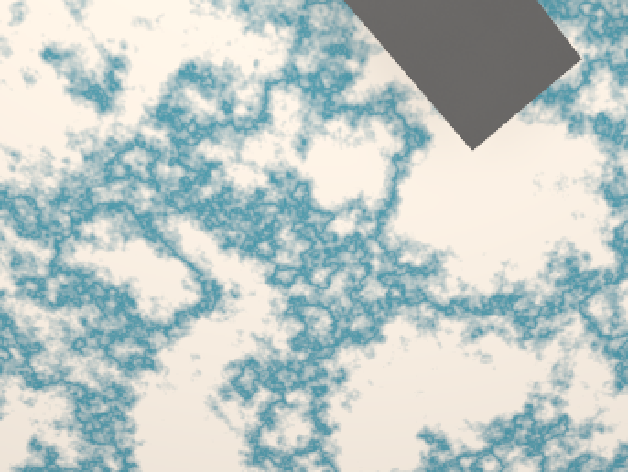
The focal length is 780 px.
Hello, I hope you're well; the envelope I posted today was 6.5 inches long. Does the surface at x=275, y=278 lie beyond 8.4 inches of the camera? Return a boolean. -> true
